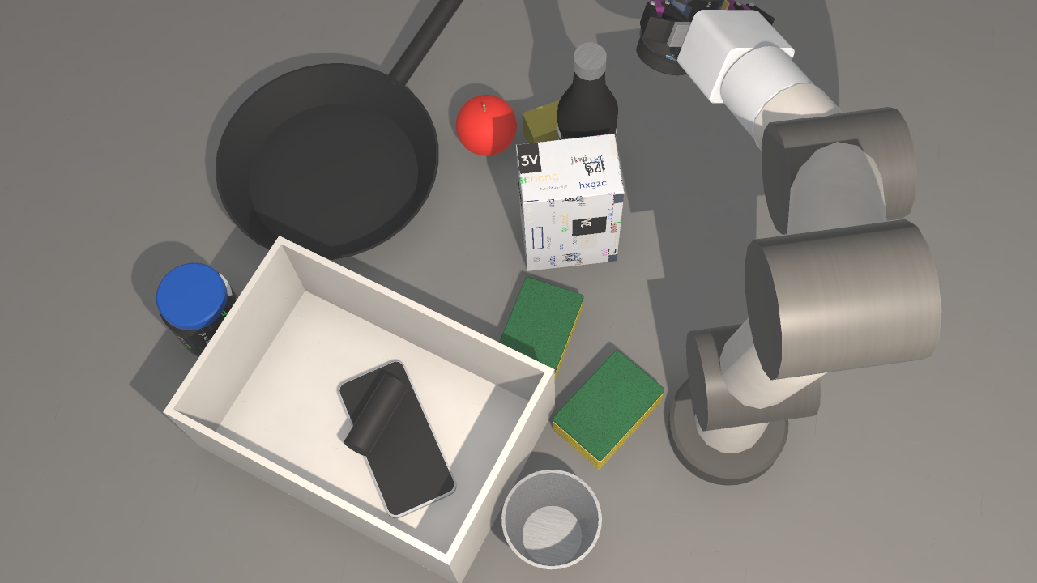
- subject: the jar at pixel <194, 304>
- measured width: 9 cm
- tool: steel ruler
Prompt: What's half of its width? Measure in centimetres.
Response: 4.5 cm

